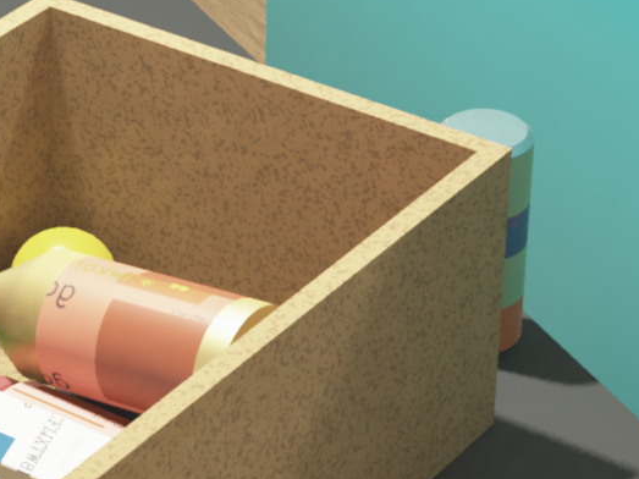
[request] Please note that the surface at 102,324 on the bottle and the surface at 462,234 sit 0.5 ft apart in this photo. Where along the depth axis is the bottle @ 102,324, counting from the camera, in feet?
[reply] 3.7 ft from the camera.
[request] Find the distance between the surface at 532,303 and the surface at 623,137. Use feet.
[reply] I get 0.5 ft.
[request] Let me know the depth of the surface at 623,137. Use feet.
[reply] The depth is 4.8 ft.
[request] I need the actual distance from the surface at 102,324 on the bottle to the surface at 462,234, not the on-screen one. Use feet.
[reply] No need to estimate: it's 0.5 ft.
